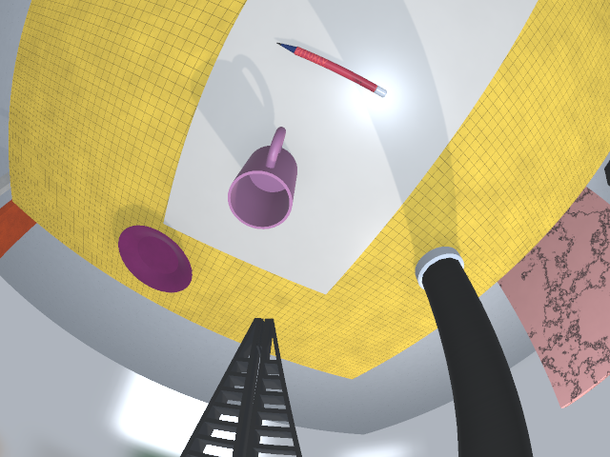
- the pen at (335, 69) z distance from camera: 25.7 centimetres
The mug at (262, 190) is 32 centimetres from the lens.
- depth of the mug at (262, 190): 32 centimetres
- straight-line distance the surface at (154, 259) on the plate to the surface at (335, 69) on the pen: 39.4 centimetres
